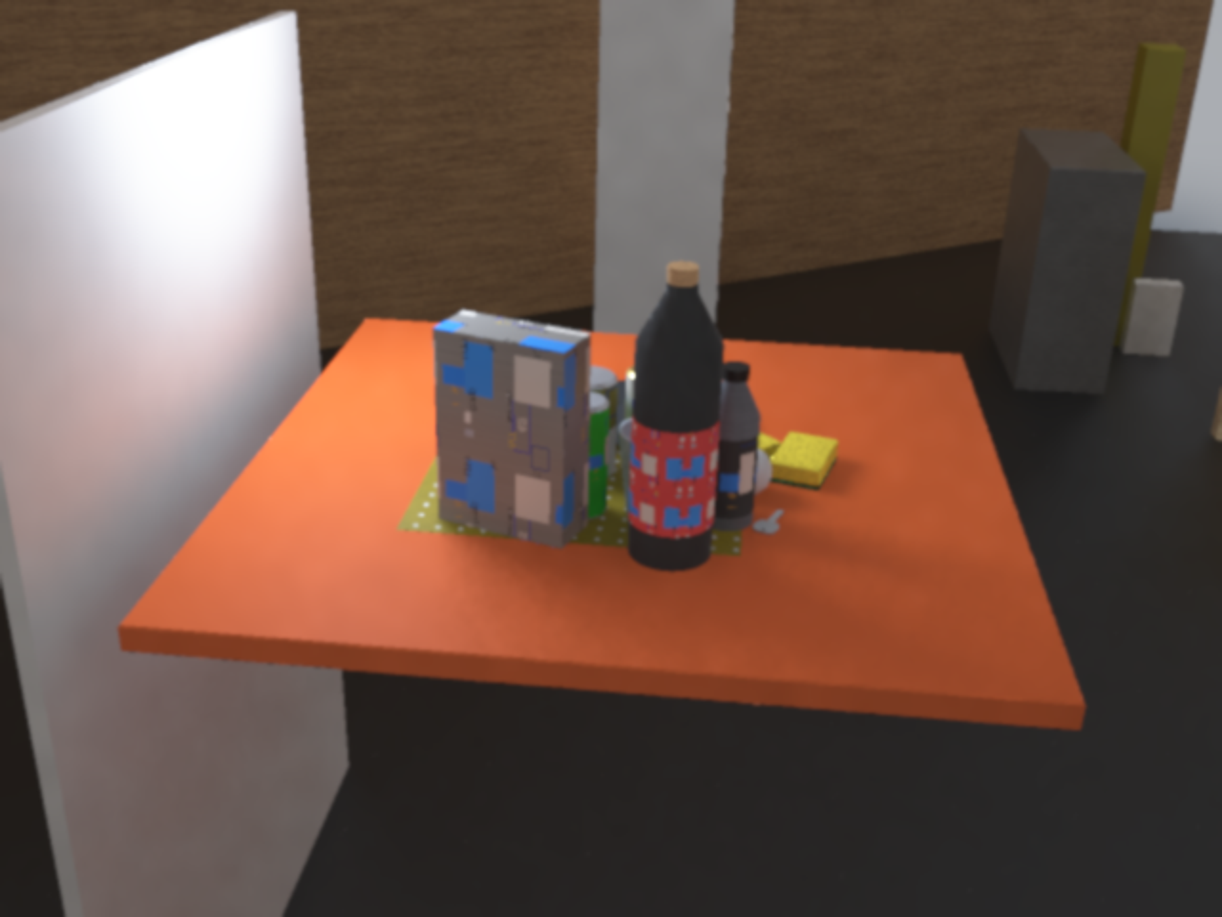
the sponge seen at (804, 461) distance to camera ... 1.59 meters
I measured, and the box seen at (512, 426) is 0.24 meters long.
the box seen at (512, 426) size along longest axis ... 0.24 meters
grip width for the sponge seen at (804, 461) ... 0.07 meters
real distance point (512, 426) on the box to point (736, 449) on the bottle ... 0.25 meters
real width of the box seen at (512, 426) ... 0.17 meters
